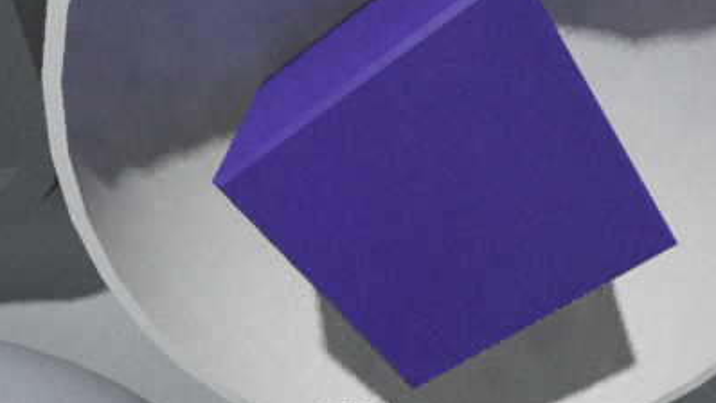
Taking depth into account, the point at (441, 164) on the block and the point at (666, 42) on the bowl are 75 mm apart.
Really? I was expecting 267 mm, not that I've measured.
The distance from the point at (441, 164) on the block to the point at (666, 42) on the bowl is 75 mm.
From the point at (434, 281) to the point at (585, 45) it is 71 mm.
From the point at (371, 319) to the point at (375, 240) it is 16 mm.
